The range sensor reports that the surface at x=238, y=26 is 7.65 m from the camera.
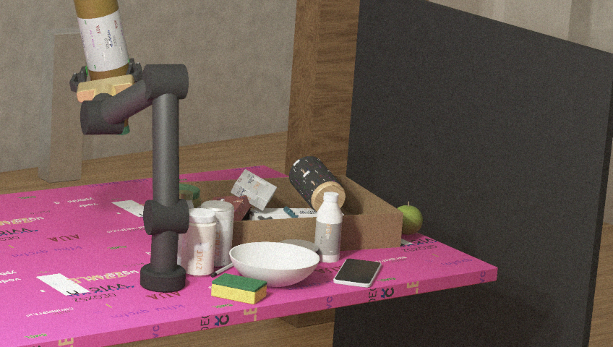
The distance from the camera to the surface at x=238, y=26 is 7.65 m.
